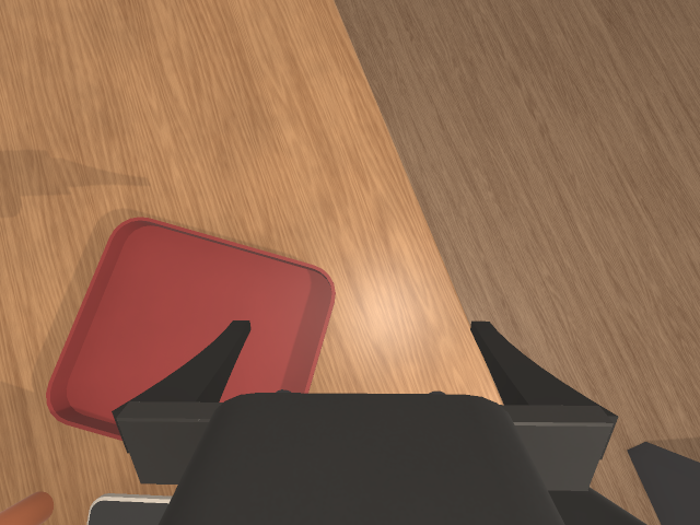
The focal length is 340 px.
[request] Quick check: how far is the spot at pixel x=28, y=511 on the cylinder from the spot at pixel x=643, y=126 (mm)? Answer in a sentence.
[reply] Taking depth into account, the spot at pixel x=28, y=511 on the cylinder and the spot at pixel x=643, y=126 are 1798 millimetres apart.
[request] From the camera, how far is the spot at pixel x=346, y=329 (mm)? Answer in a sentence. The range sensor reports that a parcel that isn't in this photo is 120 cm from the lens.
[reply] In camera coordinates, the spot at pixel x=346, y=329 has a depth of 297 millimetres.
